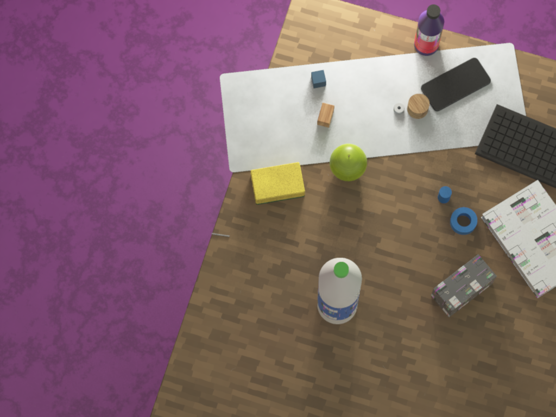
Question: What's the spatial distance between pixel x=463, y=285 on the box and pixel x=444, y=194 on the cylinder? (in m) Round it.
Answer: 0.2 m

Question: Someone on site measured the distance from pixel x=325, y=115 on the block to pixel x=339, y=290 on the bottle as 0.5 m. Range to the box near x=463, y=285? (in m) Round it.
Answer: 2.9 m

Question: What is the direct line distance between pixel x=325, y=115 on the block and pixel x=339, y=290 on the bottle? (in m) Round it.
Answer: 0.5 m

